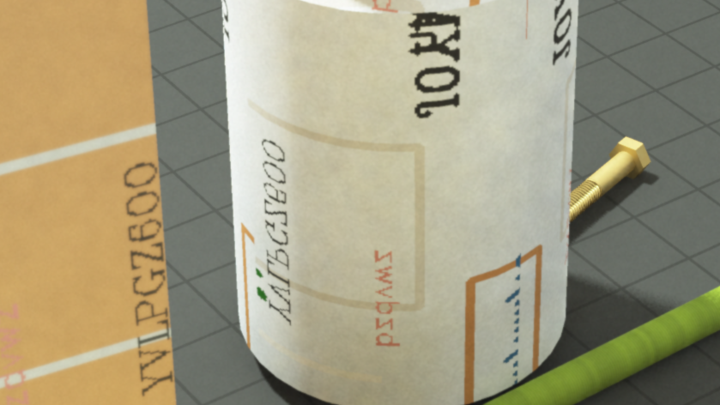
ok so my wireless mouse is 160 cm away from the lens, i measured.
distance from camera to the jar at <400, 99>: 42.6 cm
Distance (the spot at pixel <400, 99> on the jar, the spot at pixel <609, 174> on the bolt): 11.5 cm
